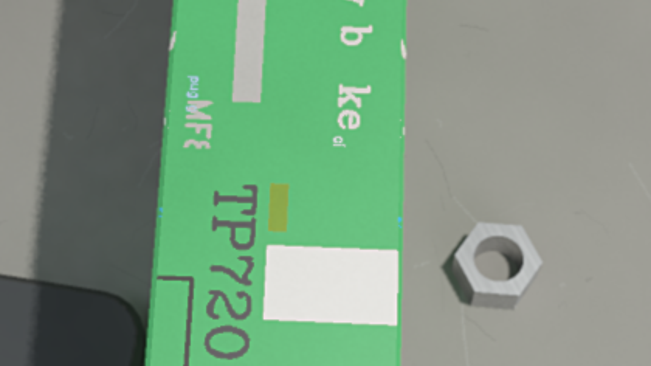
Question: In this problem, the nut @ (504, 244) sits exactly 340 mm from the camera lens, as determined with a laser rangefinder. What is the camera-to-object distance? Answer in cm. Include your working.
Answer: Distance: about 34.0 cm (as stated)
Answer: 34.0 cm
